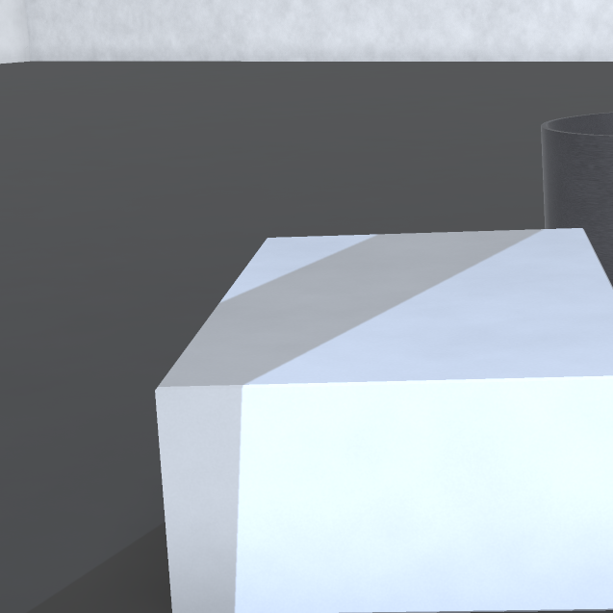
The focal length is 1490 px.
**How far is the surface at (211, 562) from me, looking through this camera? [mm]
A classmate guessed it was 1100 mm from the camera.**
441 mm from the camera.

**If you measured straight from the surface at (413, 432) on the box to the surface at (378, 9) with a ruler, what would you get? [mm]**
Looks like 3194 mm.

